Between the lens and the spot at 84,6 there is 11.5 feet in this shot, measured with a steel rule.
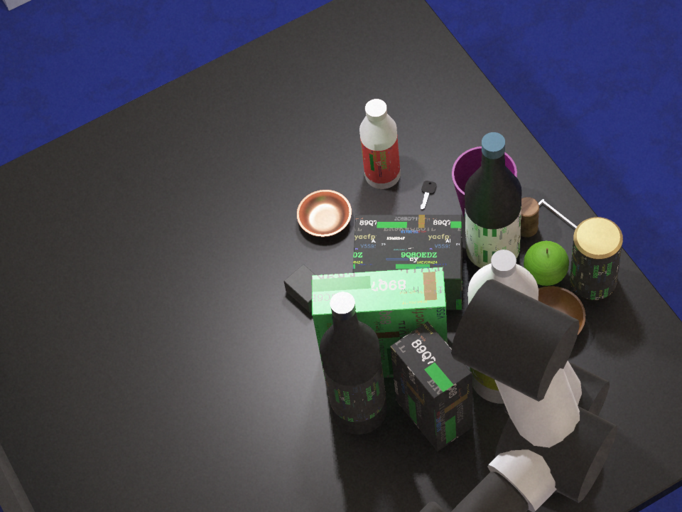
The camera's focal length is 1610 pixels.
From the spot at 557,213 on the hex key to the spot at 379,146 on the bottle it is 0.9 feet.
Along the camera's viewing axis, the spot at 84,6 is 11.5 feet out.
